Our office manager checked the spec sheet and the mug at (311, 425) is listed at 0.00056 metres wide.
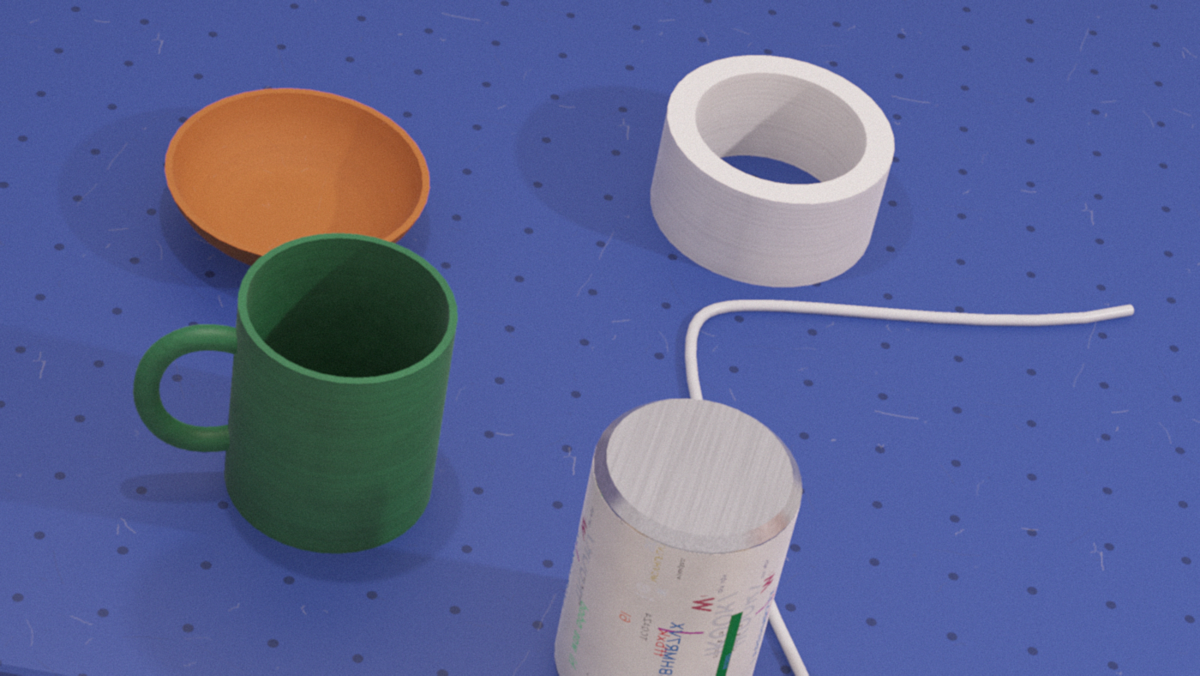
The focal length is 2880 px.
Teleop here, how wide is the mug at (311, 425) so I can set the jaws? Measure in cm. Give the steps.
0.00056 metres can't be right, so I'll go by the picture.
Distance ≈ 109.5 cm
Edge pixels: (228, 493), (435, 269)
Size in the image = sqrt((435 - 228)^2 + (493 - 269)^2) = 305 px
True size = distance * size in the image / focal length = 109.5 * 305 / 2880 = 11.6 cm
